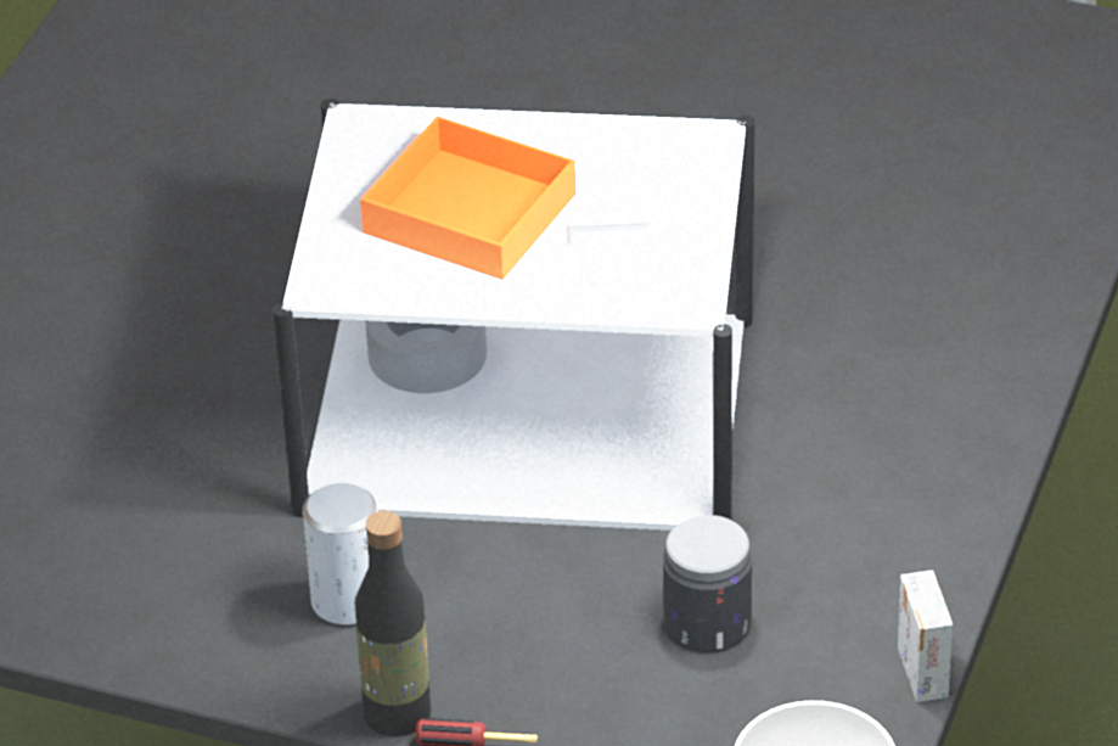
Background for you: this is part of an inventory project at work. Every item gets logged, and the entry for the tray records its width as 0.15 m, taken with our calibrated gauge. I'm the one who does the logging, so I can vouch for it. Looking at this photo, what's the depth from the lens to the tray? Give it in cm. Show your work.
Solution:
Physical size = 15.0 cm (as stated)
Opposite edges: (387, 169), (551, 224)
Apparent size = √((551 - 387)² + (224 - 169)²) = 173 px
Focal length ≈ 4070 px
Distance from the camera = focal length · physical size / apparent size = 4070 · 15.0 / 173 = 352.9 cm
